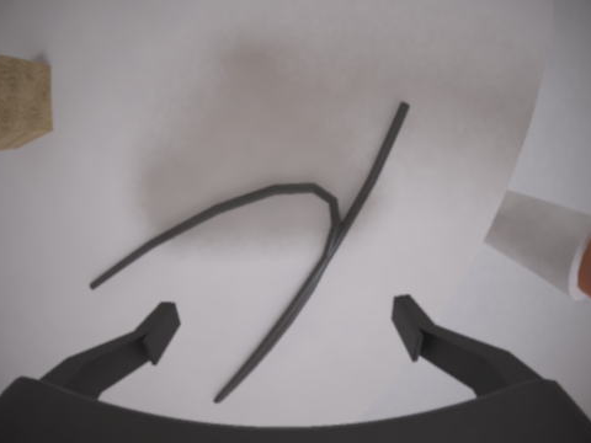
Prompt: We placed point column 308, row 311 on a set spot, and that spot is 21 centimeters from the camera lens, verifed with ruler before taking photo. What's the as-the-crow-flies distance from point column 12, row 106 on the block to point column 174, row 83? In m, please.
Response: 0.132 m.

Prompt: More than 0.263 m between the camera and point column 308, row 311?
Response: No.

